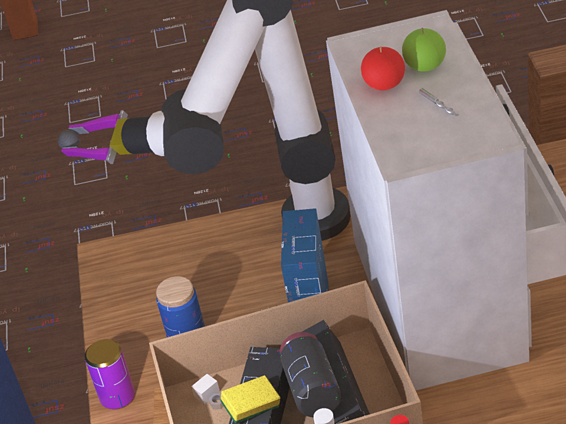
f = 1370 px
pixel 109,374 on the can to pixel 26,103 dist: 2.56 m
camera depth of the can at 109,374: 2.4 m
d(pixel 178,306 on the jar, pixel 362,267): 0.39 m
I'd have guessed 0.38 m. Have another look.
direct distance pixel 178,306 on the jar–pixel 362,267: 0.39 m
